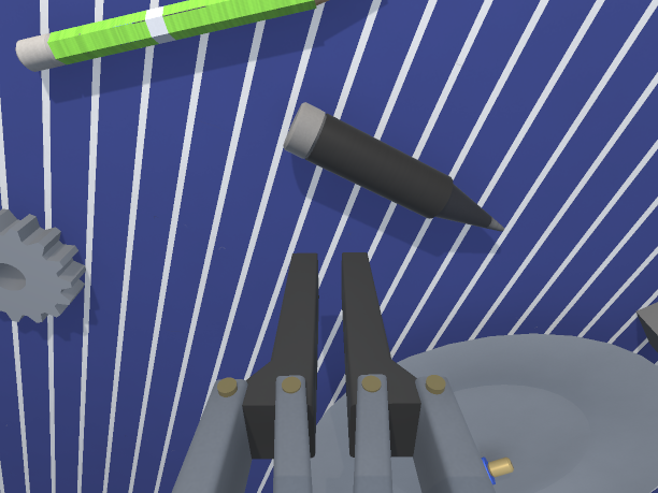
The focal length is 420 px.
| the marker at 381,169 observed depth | 14.9 cm |
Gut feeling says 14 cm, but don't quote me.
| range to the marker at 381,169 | 14.9 cm |
